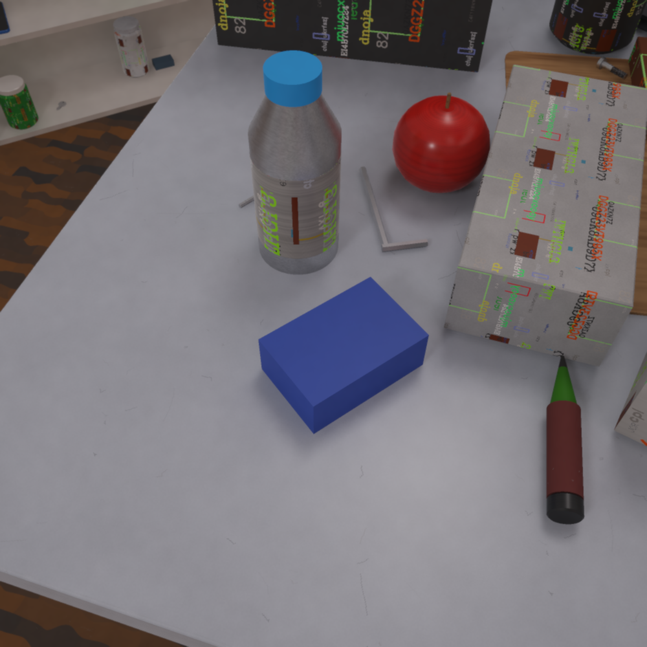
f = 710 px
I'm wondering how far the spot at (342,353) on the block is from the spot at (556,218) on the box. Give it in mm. 142 millimetres
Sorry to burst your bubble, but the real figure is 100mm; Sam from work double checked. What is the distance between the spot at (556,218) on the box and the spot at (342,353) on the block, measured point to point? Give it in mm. 100 millimetres
